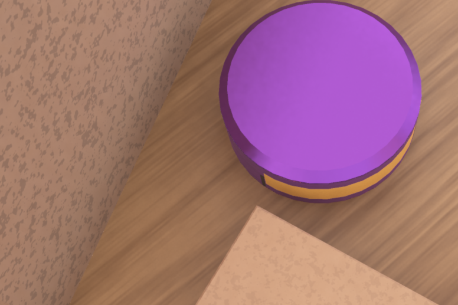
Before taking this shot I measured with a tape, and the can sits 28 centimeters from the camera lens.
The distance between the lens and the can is 28 centimeters.
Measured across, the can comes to 7 centimeters.
